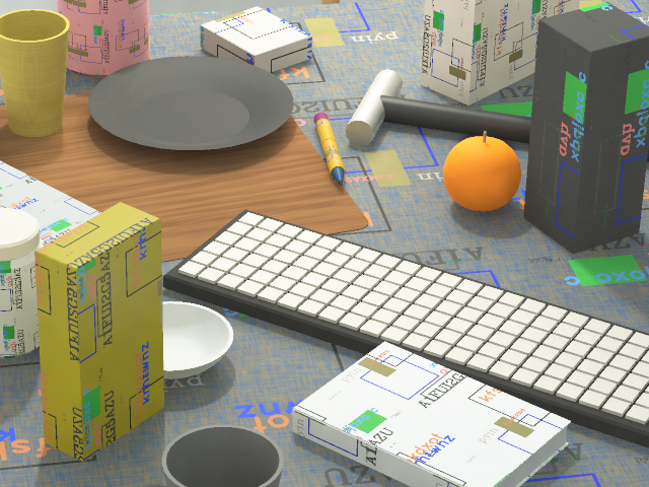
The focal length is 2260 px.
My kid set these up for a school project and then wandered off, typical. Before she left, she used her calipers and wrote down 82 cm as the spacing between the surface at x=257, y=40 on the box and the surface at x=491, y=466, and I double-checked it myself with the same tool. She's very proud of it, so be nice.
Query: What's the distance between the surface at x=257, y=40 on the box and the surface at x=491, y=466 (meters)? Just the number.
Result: 0.82
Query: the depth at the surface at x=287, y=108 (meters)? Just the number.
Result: 2.43
